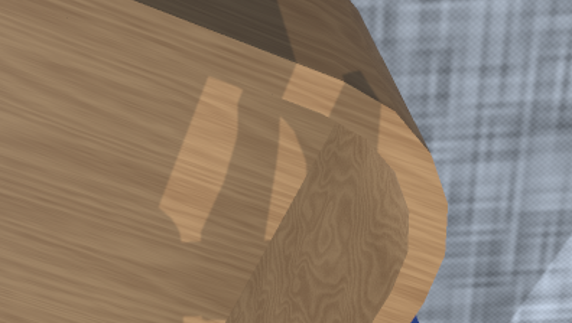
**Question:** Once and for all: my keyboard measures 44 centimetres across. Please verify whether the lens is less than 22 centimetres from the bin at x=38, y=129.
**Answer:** Nope.

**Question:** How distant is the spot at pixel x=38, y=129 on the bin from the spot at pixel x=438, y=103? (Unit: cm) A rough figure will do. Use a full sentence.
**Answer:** In the real scene, the spot at pixel x=38, y=129 on the bin and the spot at pixel x=438, y=103 are separated by 11 centimetres, point to point.

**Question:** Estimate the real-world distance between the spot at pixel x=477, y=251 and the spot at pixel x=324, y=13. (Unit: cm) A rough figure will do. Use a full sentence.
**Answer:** A straight line from the spot at pixel x=477, y=251 to the spot at pixel x=324, y=13 would be 11 centimetres long.

